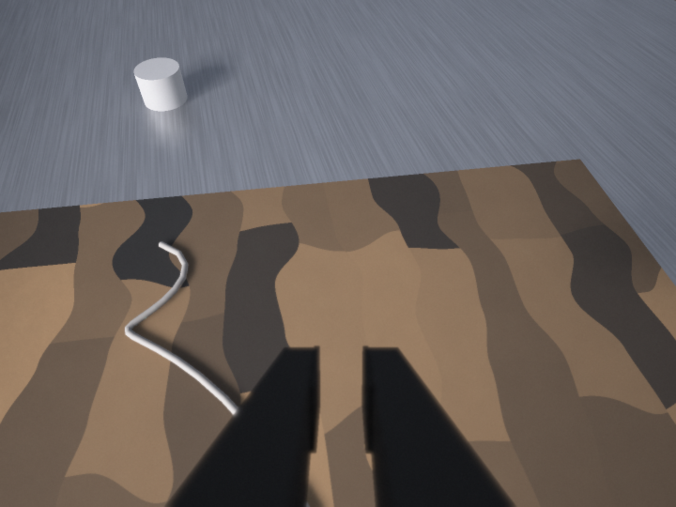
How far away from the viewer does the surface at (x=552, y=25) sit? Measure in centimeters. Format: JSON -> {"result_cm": 45}
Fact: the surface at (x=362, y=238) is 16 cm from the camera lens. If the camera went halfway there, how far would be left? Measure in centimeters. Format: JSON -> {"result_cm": 8}
